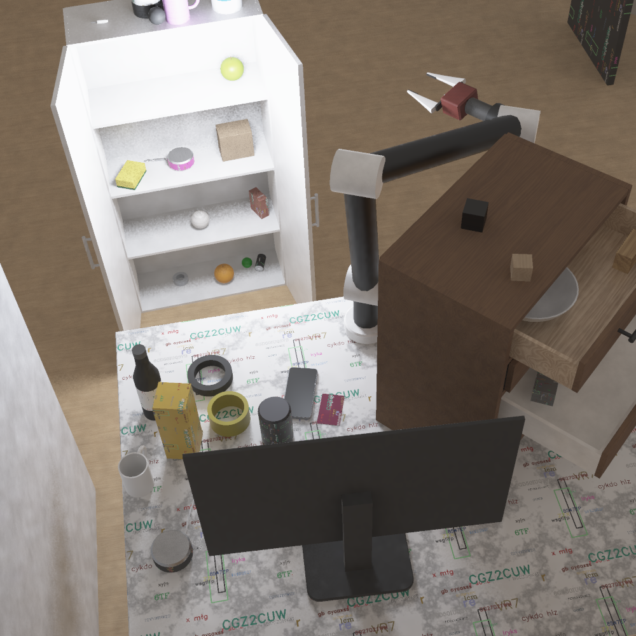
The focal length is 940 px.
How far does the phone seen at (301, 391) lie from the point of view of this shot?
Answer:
2.25 m
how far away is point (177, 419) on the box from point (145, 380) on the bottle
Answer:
0.14 m
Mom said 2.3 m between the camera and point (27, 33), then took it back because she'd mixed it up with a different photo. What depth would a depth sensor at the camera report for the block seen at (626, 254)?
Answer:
1.86 m
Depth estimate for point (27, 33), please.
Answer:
4.64 m
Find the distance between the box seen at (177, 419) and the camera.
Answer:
2.02 m
